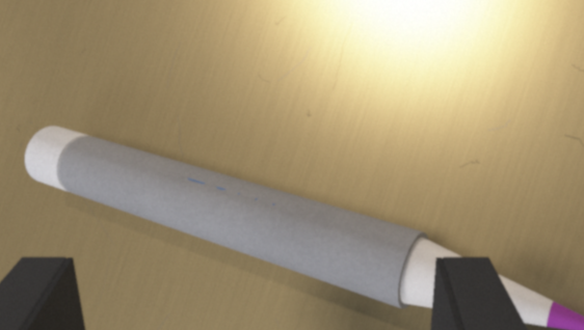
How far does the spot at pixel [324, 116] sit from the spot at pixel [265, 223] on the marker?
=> The distance is about 2.9 cm.
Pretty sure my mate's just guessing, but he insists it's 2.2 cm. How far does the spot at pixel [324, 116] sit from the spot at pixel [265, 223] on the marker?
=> Just about 2.9 cm.
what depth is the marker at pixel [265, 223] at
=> It's 13.2 cm away.
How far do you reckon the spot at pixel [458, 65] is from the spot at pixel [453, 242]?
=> It comes to 3.5 cm.
